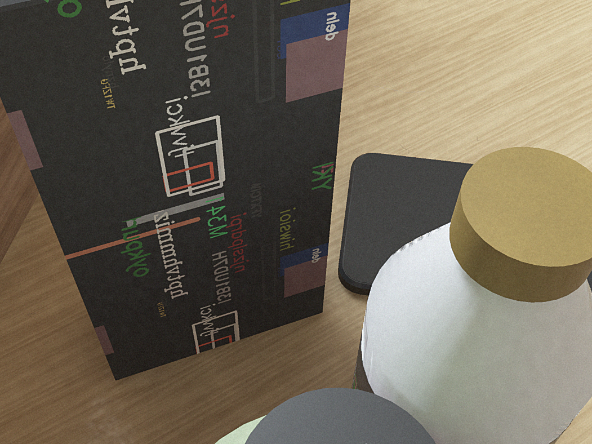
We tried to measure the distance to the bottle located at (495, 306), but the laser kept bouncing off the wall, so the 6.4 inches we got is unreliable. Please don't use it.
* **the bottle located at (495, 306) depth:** 6.2 inches
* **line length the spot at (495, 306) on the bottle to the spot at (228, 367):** 6.4 inches
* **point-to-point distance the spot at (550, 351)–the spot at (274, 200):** 4.2 inches
